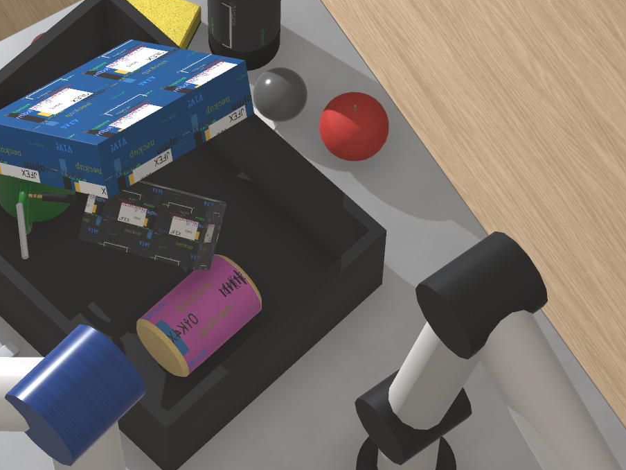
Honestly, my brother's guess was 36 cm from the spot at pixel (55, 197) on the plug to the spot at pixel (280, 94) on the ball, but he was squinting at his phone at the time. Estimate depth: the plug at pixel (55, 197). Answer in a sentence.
Its depth is about 313 cm.
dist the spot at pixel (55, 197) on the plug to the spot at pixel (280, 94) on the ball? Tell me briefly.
~27 cm
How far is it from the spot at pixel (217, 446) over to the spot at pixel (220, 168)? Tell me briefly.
About 31 cm apart.
